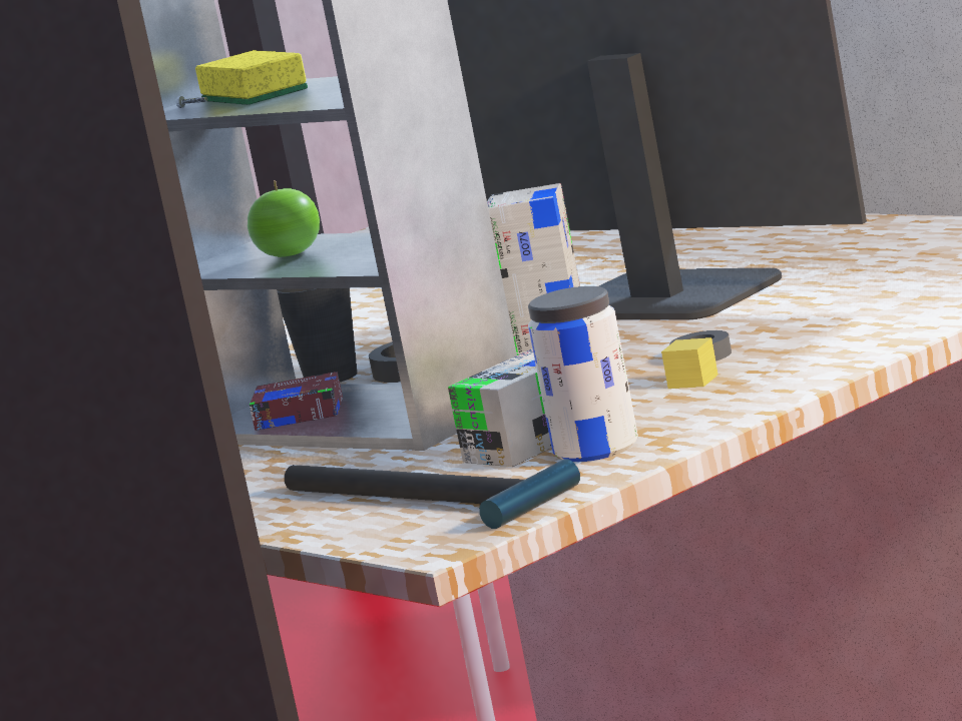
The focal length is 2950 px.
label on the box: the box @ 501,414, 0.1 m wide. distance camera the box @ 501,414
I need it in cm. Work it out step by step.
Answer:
True size = 10.0 cm (given)
Endpoints: (455, 421), (542, 403)
Size in the image = √((542 - 455)² + (421 - 403)²) = 89 px
Depth = focal length × true size / size in the image = 2950 × 10.0 / 89 = 331.5 cm
